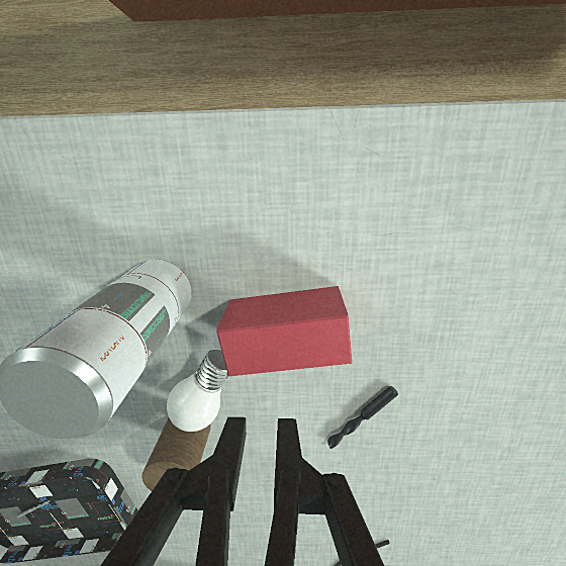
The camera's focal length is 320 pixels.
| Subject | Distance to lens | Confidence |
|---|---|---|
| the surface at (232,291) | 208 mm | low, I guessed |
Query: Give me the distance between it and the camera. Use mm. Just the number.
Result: 268
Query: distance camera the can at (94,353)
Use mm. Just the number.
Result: 147
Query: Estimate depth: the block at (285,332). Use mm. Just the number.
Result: 219
